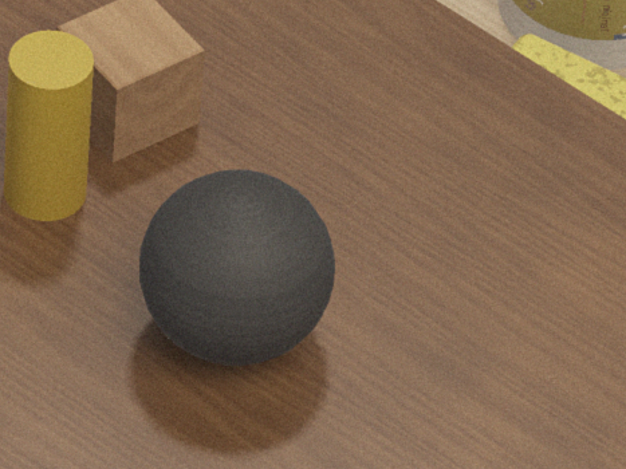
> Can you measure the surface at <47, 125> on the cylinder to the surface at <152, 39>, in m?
0.06 m
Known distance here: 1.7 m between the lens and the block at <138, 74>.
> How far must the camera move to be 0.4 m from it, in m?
1.3 m
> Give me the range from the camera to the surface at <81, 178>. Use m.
1.69 m
